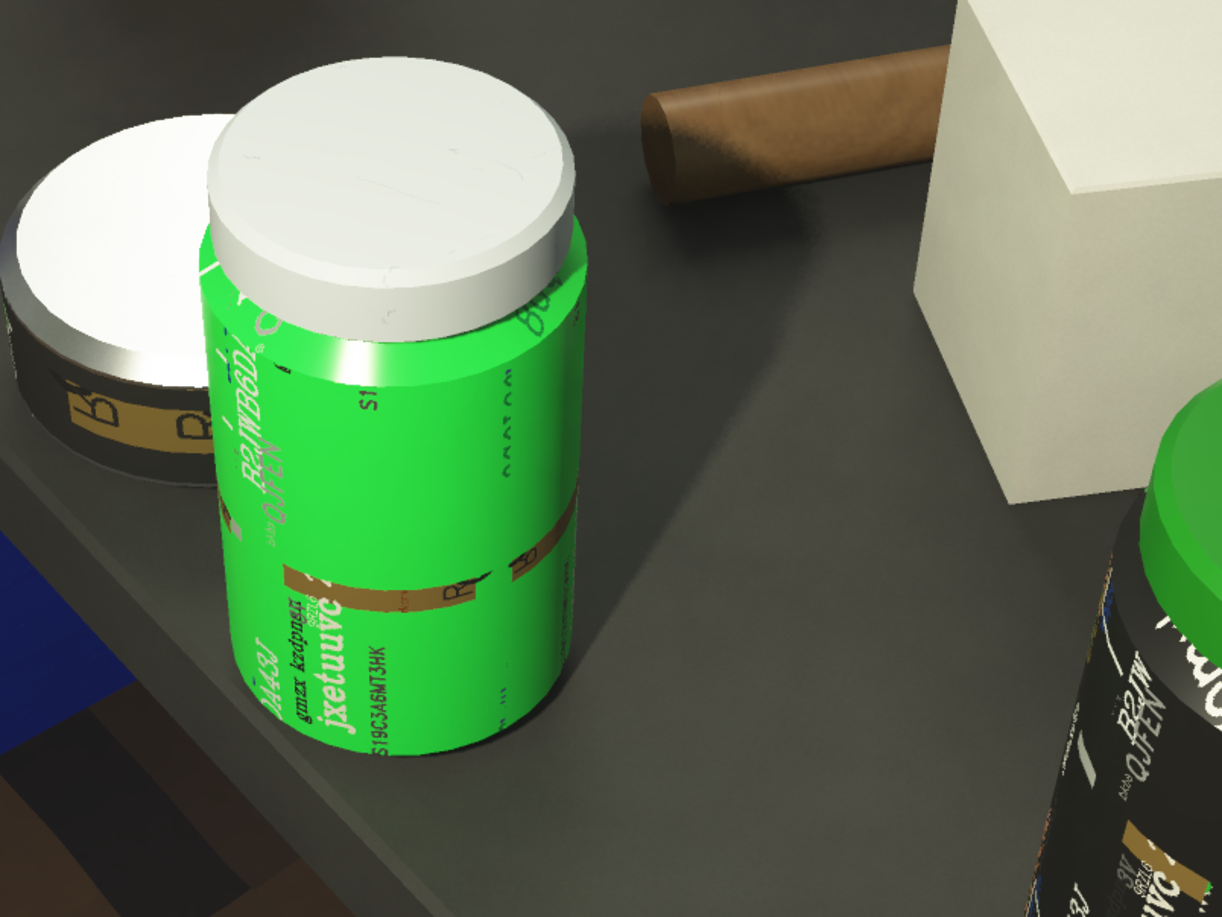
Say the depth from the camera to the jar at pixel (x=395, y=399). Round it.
Approx. 42 cm

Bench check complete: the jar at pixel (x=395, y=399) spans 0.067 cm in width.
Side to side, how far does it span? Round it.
It looks closer to 6 cm, so I'd double-check that 0.067 cm.

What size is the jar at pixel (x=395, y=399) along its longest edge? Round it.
Approx. 12 cm

